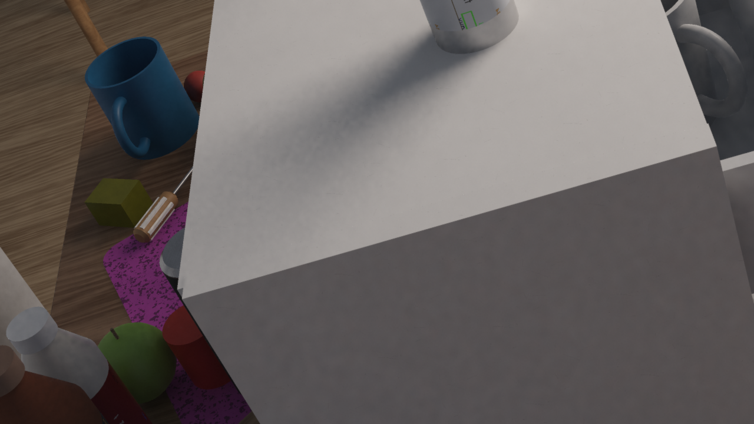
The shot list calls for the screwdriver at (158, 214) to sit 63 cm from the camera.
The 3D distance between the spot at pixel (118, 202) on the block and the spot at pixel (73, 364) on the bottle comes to 30 cm.
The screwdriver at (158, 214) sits 113 cm from the camera.
